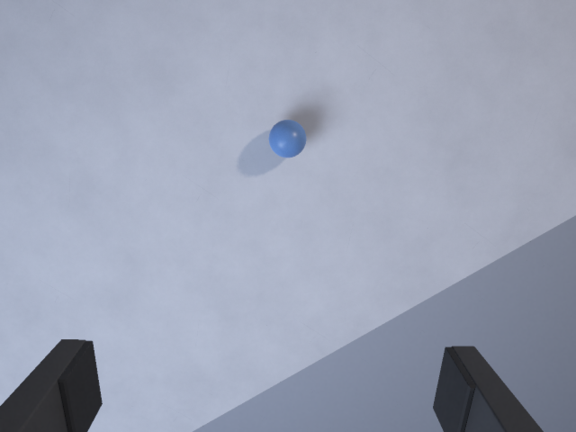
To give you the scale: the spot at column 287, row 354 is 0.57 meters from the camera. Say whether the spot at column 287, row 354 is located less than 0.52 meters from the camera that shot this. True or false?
False

